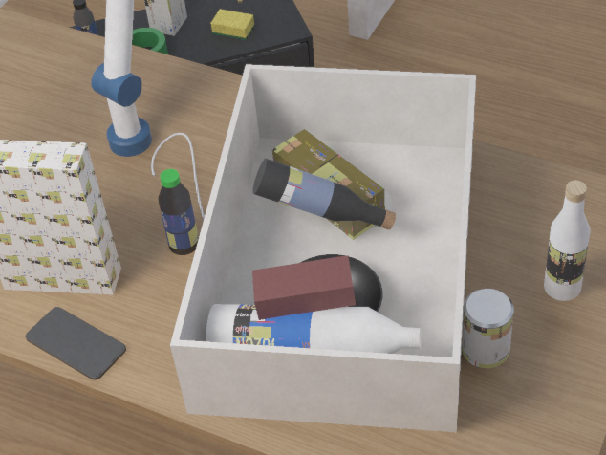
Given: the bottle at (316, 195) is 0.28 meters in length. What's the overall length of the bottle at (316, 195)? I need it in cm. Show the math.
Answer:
Actual size: about 28.0 cm (given)
No estimate is needed, so the answer is 28.0 cm.
